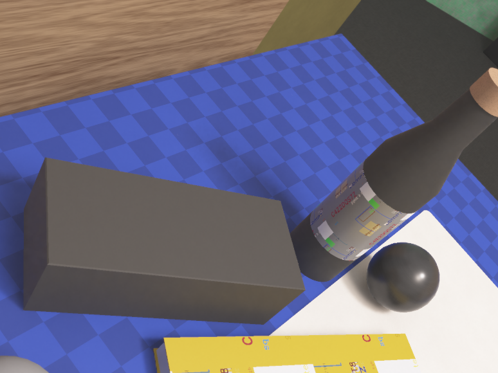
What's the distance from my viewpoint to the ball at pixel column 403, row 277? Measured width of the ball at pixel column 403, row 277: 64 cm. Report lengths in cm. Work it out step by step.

64 cm can't be right, so I'll go by the picture.
True size ~ 6.4 cm
Opposite edges: (370, 261), (435, 293)
Apparent size = sqrt((435 - 370)**2 + (293 - 261)**2) = 72 px
Focal length ~ 590 px
Distance from the camera = focal length * true size / apparent size = 590 * 6.4 / 72 = 52.4 cm
